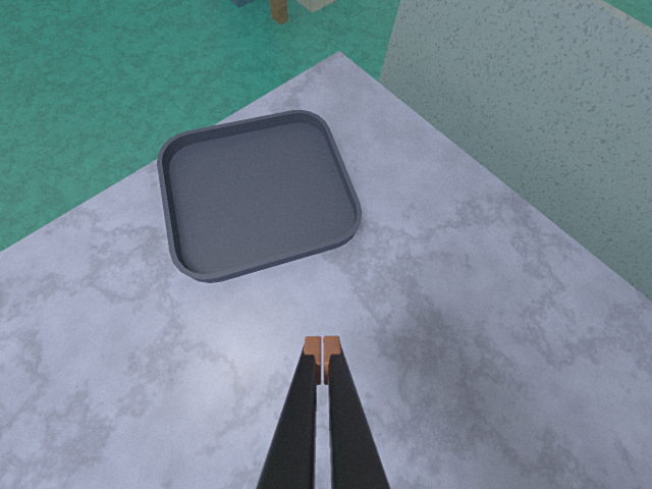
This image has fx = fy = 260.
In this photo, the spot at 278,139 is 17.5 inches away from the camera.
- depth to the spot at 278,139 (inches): 17.5
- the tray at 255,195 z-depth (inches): 16
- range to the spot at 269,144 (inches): 17.3
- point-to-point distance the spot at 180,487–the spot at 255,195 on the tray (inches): 14.3
